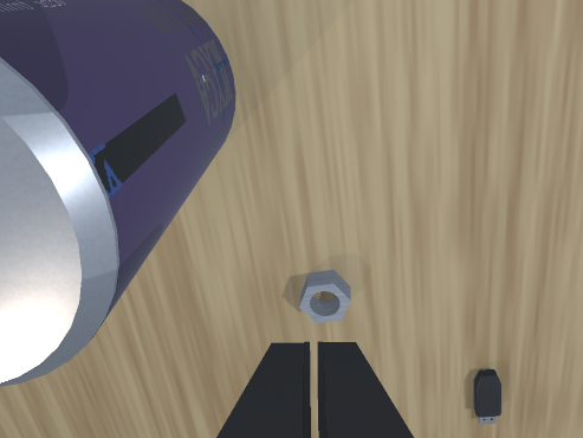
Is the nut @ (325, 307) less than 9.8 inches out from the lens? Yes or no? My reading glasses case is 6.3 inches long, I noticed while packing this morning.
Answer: Yes
